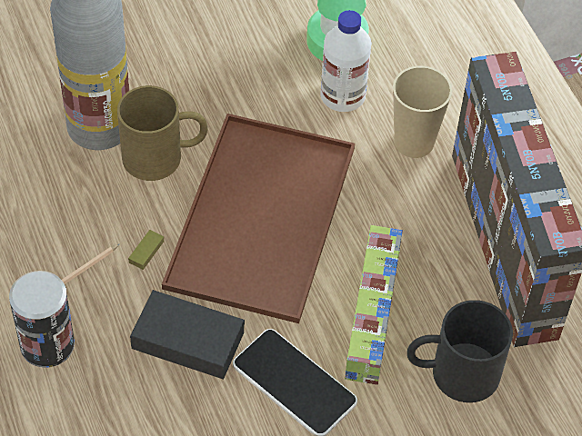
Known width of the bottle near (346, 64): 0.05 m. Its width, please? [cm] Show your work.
True span = 5.0 cm, as given
No estimate is needed, so the answer is 5.0 cm.
